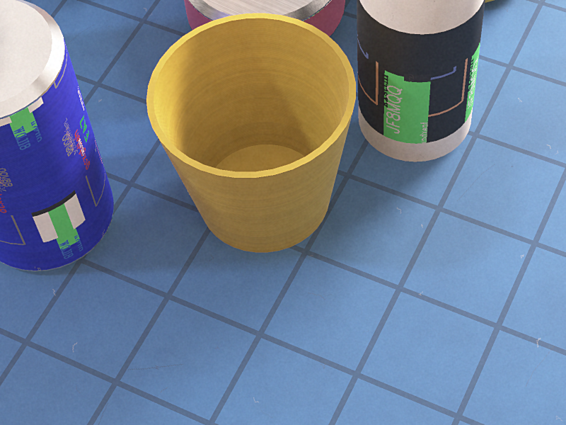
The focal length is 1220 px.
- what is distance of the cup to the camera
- 0.59m
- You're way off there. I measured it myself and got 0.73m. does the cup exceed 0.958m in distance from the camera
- no
